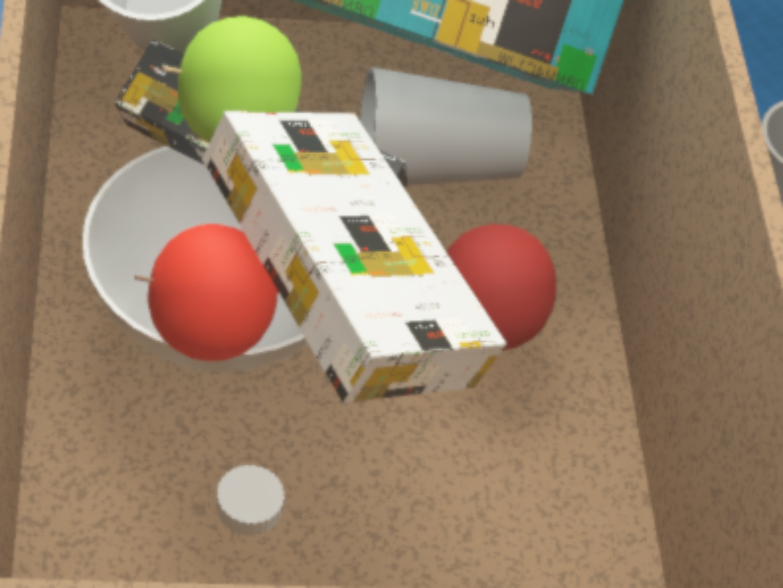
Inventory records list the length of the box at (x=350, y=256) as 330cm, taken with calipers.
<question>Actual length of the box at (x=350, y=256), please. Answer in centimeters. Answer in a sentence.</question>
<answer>It looks closer to 18.6cm, so I'd double-check that 330cm.</answer>
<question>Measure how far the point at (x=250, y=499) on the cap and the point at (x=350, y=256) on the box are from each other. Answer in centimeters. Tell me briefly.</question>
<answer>About 16.8cm.</answer>
